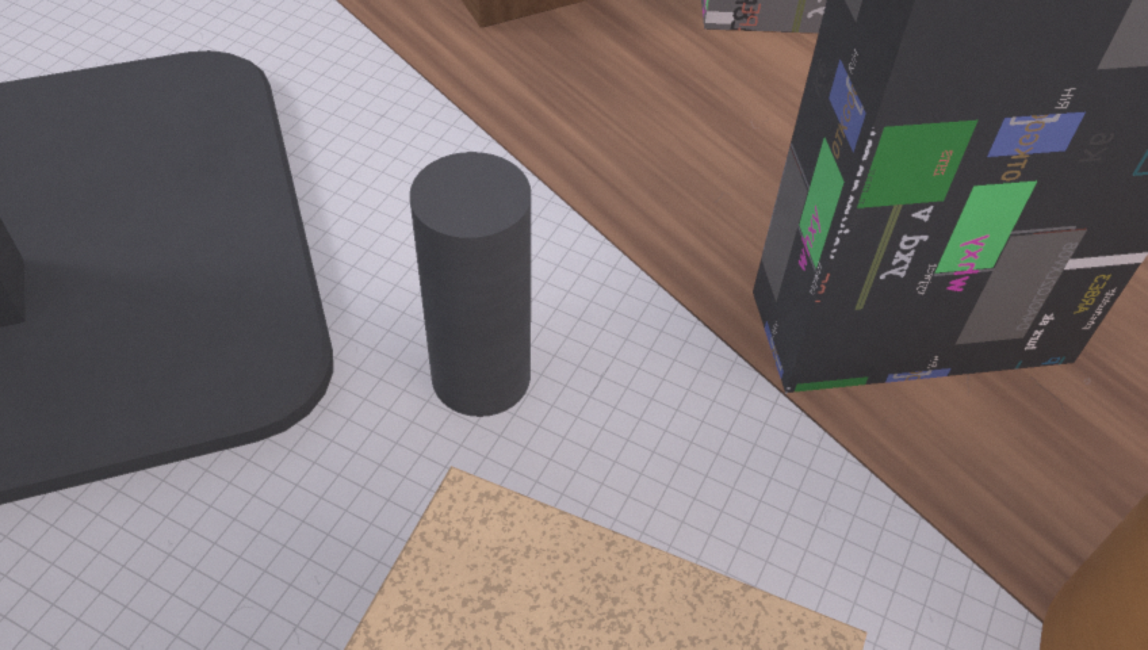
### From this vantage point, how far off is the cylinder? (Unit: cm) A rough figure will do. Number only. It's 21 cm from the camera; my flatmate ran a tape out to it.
21

